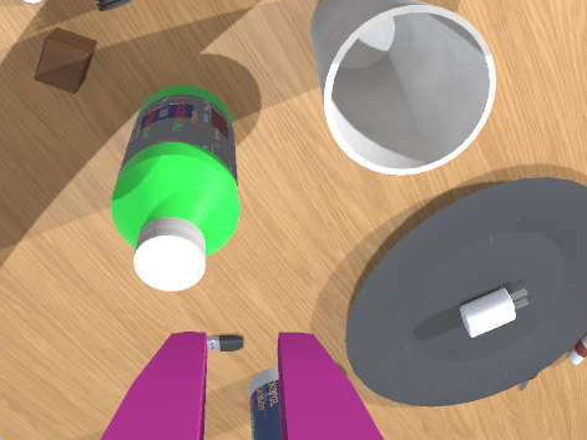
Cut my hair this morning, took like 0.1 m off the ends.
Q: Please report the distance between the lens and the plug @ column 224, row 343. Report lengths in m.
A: 0.42 m
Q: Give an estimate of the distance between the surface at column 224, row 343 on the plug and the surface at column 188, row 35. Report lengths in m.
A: 0.243 m
